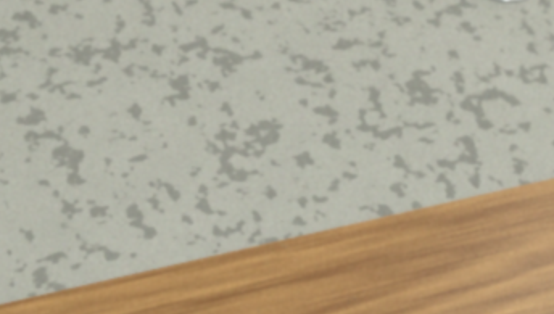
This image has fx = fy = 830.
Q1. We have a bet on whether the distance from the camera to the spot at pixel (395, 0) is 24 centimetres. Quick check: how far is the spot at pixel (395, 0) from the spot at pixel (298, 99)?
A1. 6.8 centimetres

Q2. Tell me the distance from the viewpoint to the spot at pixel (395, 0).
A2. 32.3 centimetres

